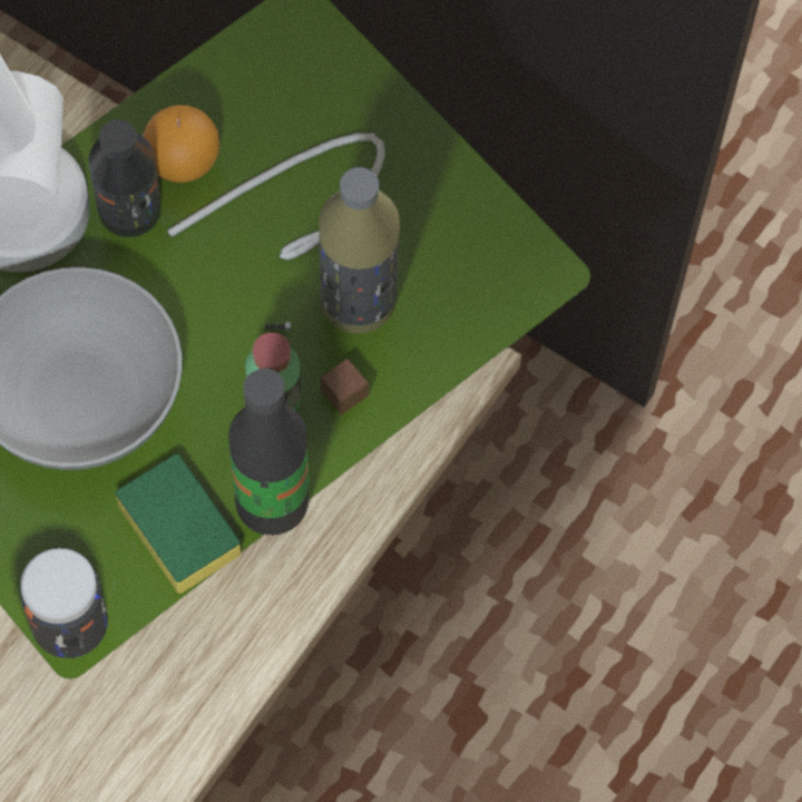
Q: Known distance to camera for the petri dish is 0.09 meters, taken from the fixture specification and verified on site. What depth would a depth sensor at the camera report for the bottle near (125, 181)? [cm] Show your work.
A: Physical size ≈ 5.3 cm
Opposite edges: (93, 183), (157, 173)
Size in the image = √((157 - 93)² + (183 - 173)²) = 65 px
Focal length ≈ 2620 px
Depth = focal length · physical size / size in the image = 2620 · 5.3 / 65 = 213.6 cm
